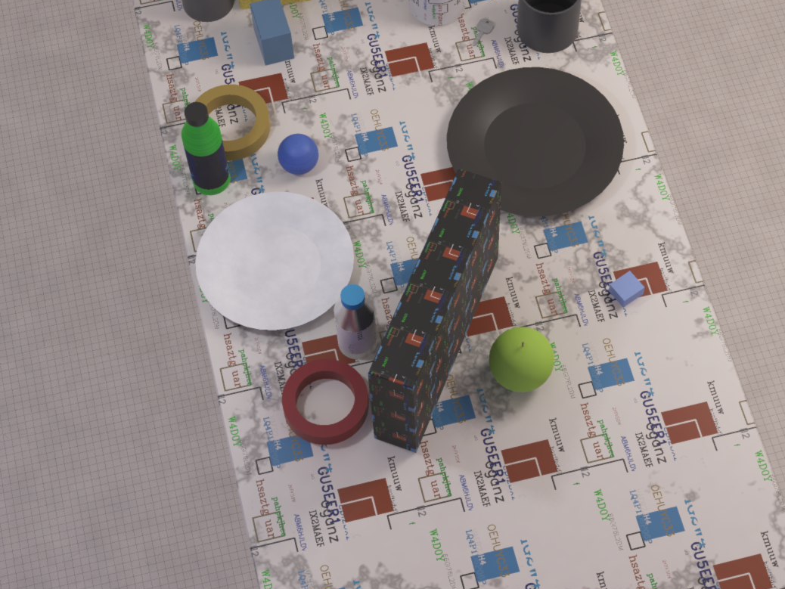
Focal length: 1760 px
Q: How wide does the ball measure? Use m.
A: That'd be about 0.05 m.
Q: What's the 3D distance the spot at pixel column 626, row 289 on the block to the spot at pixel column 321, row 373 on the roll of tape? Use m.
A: Estimated: 0.42 m.
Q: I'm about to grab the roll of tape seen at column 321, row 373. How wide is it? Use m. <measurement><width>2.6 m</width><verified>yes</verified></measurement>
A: It looks closer to 0.11 m, so I'd double-check that 2.6 m.
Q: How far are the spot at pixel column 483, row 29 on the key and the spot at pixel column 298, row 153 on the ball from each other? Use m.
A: Looks like 0.35 m.
